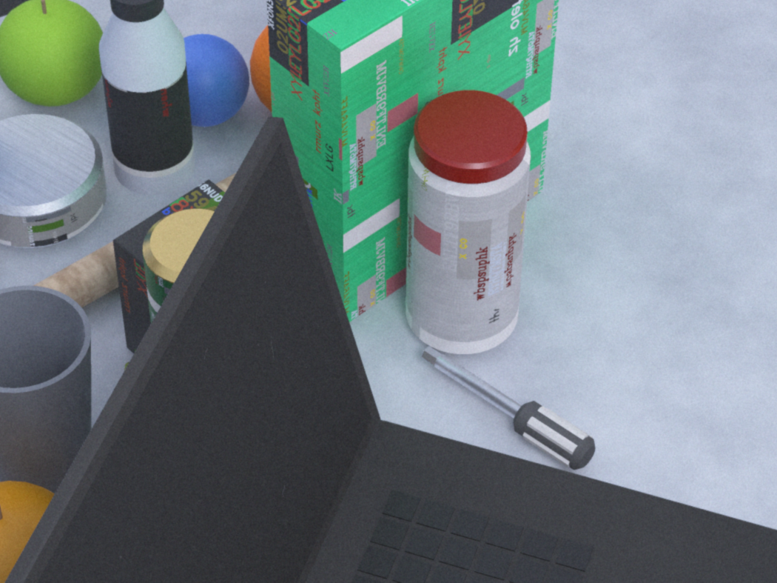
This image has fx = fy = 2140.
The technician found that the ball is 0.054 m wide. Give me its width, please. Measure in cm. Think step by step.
True size ≈ 5.4 cm (as stated)
So the width is 5.4 cm.
